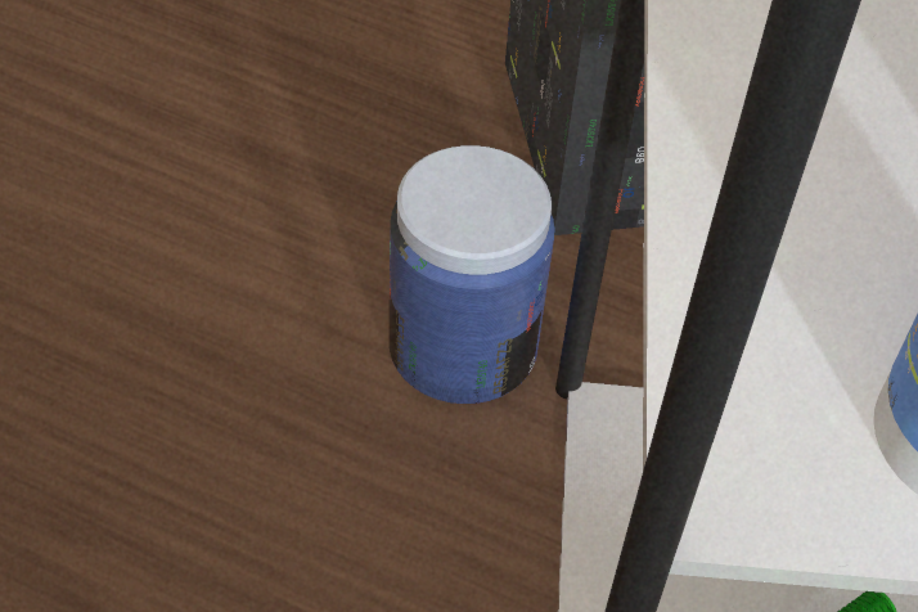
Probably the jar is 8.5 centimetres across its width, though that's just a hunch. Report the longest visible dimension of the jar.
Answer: 13.5 centimetres
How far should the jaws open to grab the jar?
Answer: 7.7 centimetres
